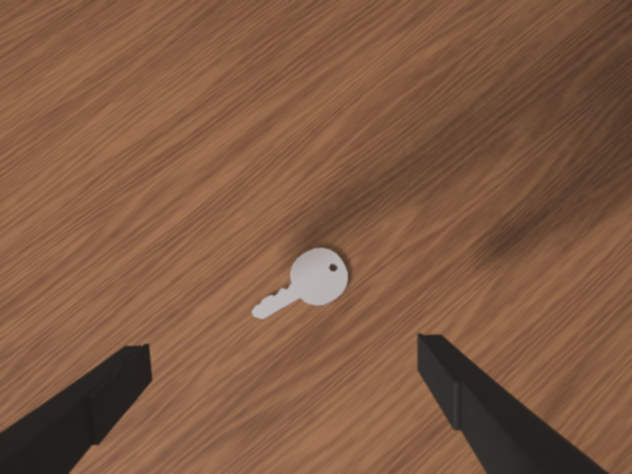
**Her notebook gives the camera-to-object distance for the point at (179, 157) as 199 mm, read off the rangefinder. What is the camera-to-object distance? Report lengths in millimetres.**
According to the information above, 199 mm.

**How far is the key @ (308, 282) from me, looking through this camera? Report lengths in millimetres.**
It's 172 mm away.

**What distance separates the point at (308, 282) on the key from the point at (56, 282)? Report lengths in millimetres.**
I get 127 mm.

